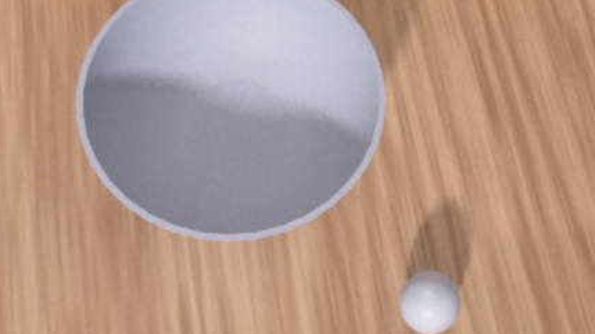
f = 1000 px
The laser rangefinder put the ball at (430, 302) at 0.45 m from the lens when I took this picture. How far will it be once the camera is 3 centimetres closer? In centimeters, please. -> It works out to 42 centimetres.
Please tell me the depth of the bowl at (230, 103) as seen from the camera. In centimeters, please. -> 50.8 centimetres from the camera.
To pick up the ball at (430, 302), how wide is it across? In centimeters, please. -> 2.7 centimetres
